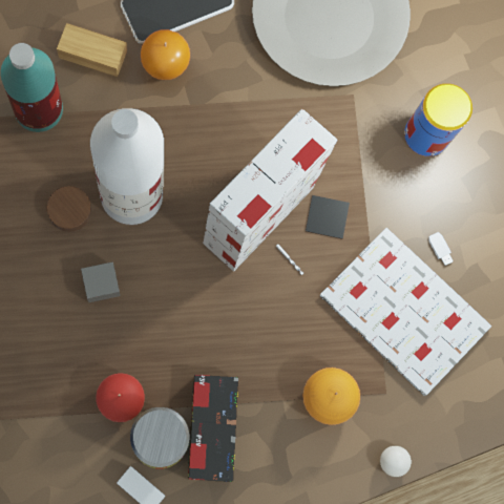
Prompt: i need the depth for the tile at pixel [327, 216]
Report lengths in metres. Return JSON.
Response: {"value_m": 1.56}

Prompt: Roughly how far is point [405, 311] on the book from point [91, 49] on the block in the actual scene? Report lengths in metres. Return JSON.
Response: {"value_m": 0.57}

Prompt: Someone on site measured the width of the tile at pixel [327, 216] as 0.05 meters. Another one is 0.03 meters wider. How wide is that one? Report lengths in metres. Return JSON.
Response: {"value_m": 0.08}

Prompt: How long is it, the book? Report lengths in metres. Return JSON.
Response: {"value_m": 0.18}

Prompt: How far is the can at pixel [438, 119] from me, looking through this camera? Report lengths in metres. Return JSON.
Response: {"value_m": 1.4}

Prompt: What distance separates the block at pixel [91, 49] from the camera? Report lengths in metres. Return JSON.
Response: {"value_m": 1.5}

